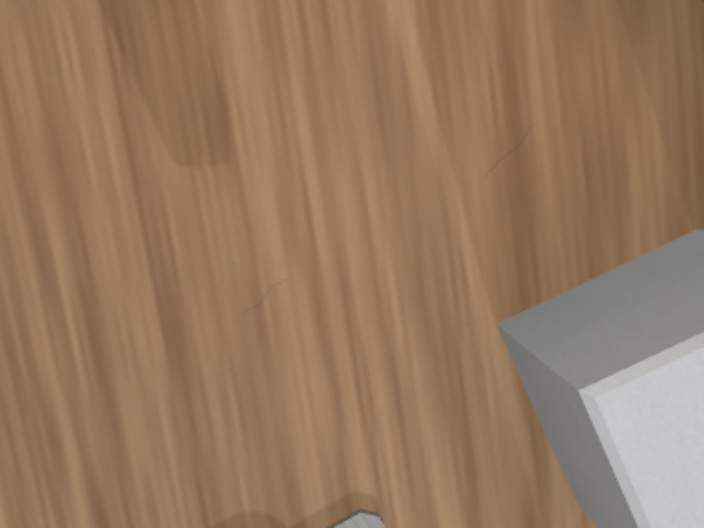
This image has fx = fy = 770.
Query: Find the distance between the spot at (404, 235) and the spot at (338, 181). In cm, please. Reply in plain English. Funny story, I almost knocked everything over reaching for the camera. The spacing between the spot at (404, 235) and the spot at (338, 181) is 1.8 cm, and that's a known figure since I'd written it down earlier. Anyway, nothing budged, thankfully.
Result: No need to estimate: it's 1.8 cm.
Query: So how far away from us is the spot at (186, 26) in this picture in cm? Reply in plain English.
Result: Depth: 15.9 cm.
